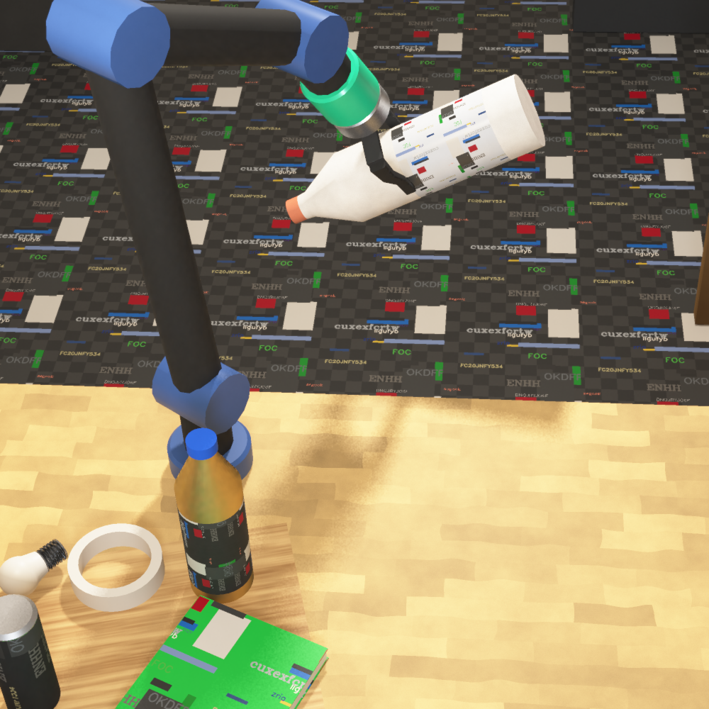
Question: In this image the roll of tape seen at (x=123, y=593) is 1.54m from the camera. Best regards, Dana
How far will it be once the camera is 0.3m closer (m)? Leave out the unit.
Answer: 1.24

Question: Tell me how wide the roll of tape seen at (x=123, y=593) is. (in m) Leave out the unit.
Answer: 0.1

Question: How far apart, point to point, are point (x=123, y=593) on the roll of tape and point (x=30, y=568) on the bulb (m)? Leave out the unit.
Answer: 0.1

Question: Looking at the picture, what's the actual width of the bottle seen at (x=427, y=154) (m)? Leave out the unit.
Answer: 0.09

